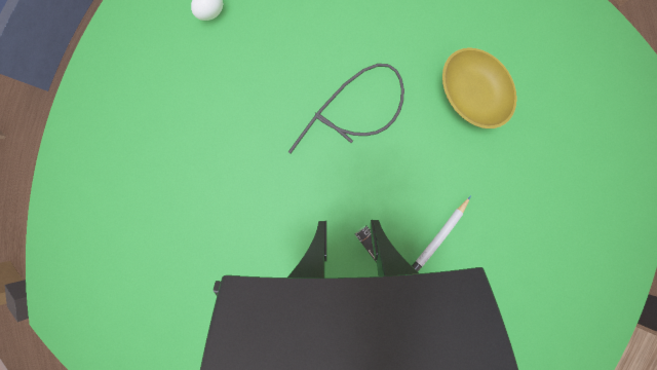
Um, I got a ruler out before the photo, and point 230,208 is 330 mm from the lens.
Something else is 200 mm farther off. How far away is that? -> It works out to 530 mm.
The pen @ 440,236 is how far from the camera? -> 306 mm from the camera.
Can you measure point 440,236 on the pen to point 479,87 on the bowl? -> It comes to 205 mm.
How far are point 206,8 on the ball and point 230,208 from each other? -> It comes to 282 mm.
